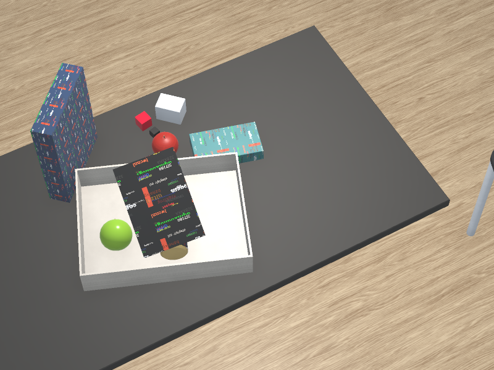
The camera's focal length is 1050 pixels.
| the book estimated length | 0.22 meters |
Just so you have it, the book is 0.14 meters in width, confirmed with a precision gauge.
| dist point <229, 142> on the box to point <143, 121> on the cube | 0.21 meters |
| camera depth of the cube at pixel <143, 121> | 2.48 meters |
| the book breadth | 0.14 meters |
